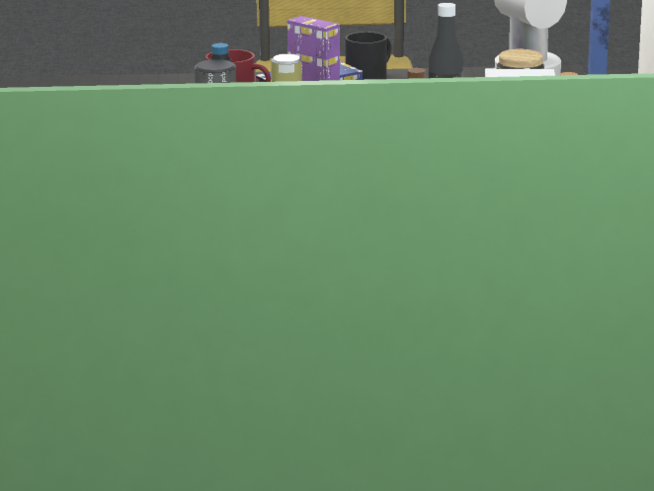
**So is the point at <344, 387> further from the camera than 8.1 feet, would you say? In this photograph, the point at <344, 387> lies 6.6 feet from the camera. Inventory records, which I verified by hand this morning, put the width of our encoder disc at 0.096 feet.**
no

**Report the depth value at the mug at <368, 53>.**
about 8.1 feet

